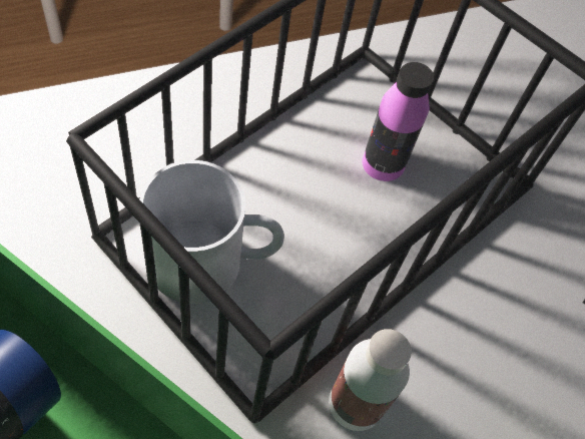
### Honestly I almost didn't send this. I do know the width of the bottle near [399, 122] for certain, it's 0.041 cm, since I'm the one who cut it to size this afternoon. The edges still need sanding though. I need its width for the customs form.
About 0.041 meters, going by the photo. Is 0.041 cm a typo?

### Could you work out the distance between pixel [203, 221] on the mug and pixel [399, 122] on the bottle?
0.204 meters

